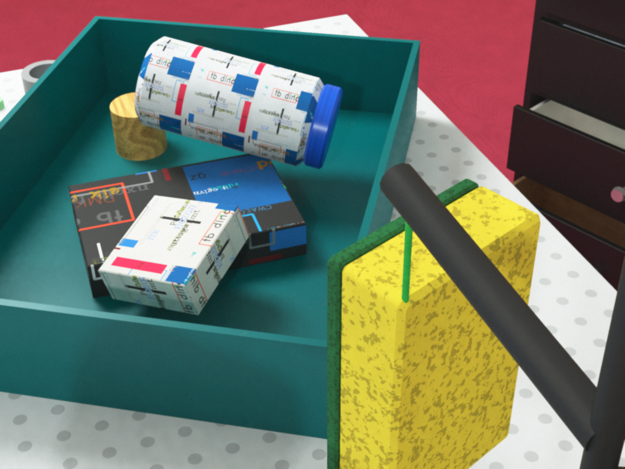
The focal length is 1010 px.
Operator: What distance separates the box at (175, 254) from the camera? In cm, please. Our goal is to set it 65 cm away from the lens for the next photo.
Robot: 66 cm
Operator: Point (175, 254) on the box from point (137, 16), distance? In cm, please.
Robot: 243 cm
